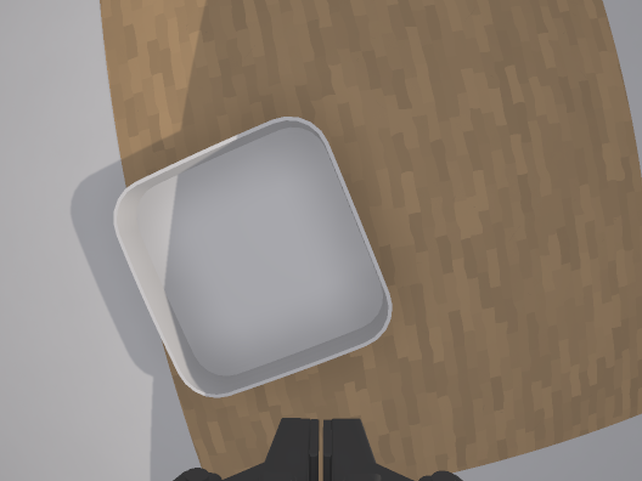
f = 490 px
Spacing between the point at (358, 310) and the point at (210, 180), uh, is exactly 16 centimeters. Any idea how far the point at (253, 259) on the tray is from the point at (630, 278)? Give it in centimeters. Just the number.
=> 34
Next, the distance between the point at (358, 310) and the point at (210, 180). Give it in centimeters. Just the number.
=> 16
